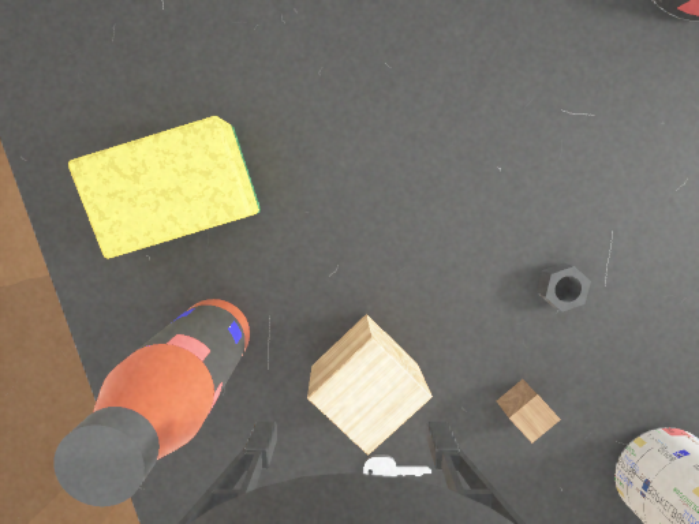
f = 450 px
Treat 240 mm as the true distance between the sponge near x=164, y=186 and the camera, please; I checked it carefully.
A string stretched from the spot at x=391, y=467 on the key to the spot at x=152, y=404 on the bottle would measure 190 mm.
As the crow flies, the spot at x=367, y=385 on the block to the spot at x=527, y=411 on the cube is 108 mm.
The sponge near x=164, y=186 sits 240 mm from the camera.
